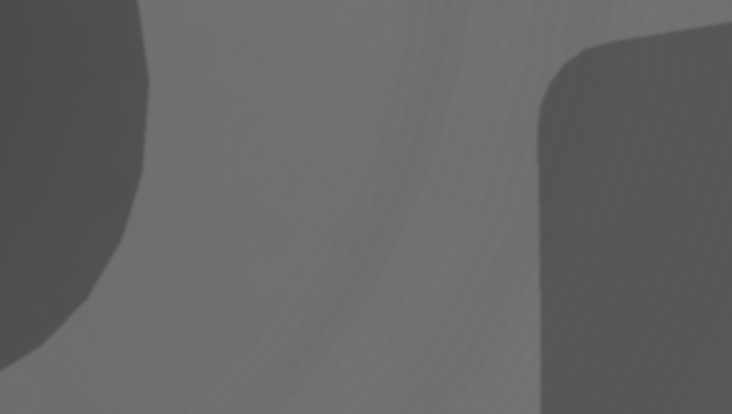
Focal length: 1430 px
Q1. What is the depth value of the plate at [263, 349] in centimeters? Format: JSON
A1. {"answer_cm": 12.4}

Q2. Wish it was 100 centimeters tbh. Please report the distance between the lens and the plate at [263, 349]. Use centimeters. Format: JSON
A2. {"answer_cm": 12.4}

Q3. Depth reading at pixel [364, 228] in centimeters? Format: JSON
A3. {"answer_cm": 12.1}

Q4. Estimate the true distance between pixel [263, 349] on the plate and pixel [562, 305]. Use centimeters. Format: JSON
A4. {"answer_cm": 2.7}

